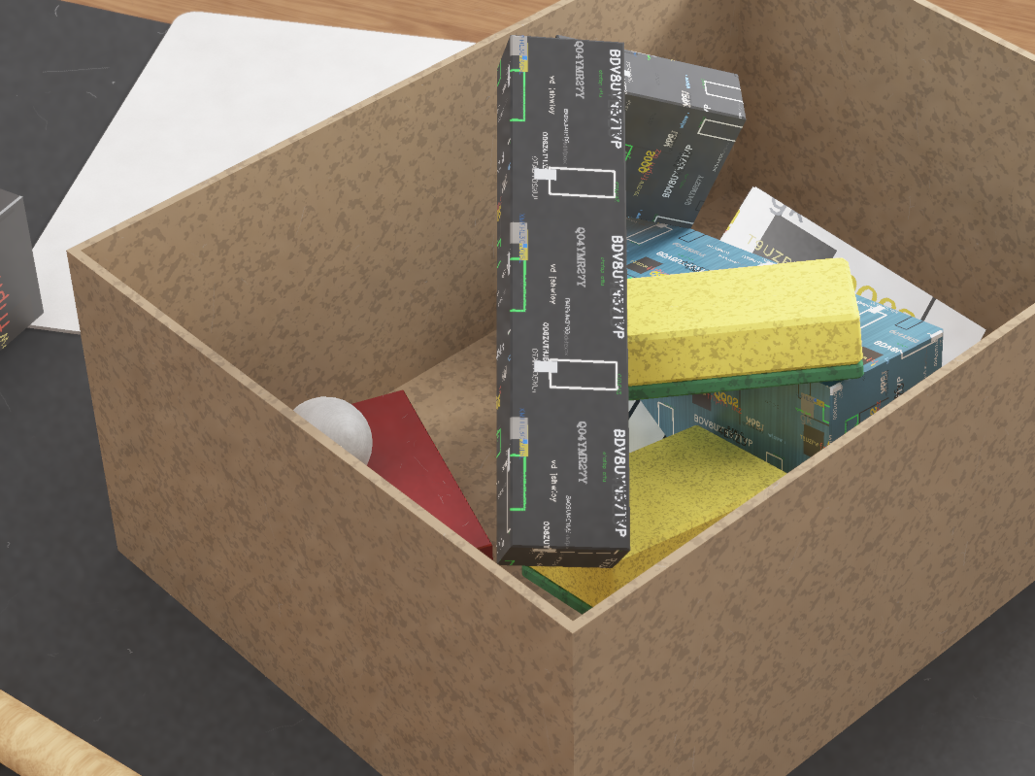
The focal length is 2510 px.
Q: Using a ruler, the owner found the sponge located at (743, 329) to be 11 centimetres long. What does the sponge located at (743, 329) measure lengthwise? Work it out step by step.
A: True span ~ 11.0 cm (as stated)
So the length is 11.0 cm.
